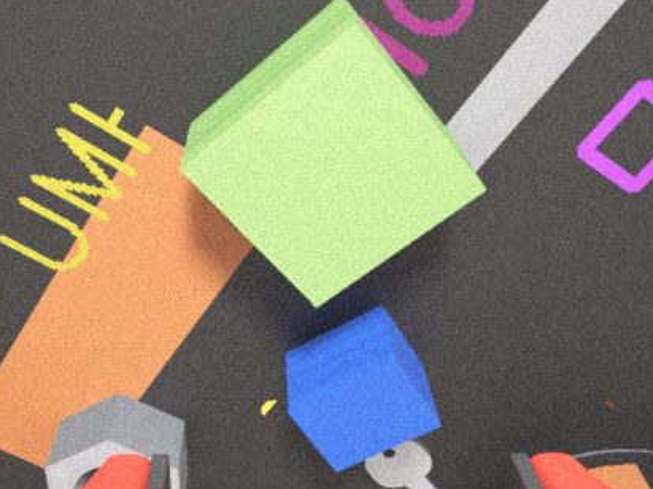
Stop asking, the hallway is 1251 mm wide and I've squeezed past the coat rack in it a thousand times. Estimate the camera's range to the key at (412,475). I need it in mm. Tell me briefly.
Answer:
The camera is 240 mm from the key at (412,475).
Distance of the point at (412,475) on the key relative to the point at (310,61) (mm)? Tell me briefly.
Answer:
It's about 146 mm.
